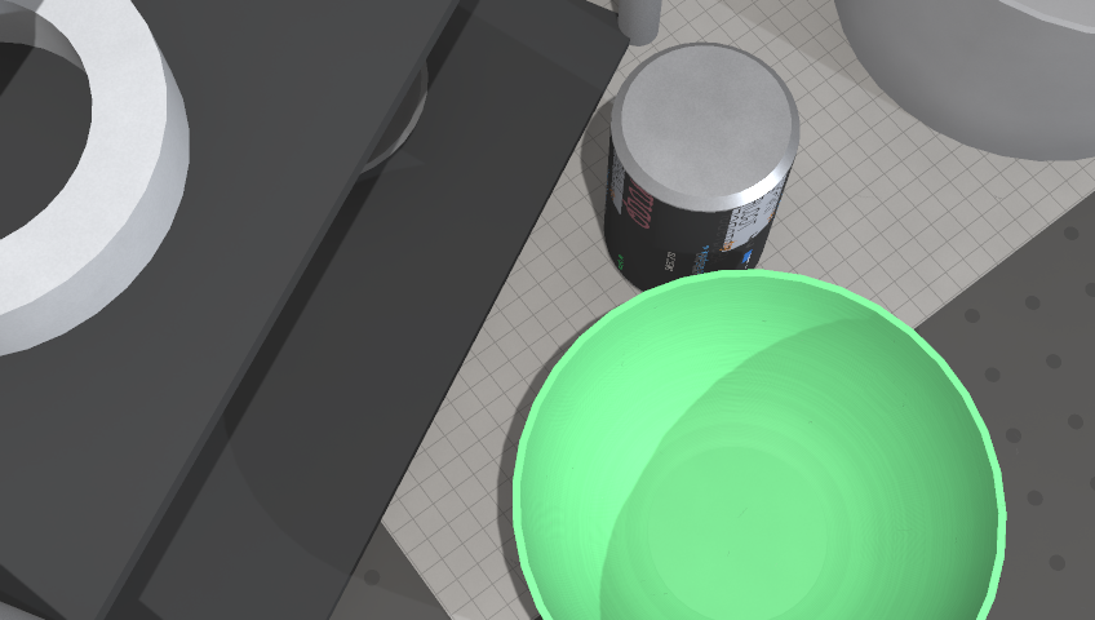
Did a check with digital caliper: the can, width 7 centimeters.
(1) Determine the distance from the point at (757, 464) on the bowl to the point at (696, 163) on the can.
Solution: About 15 centimeters.
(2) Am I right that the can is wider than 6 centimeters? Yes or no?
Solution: Yes.
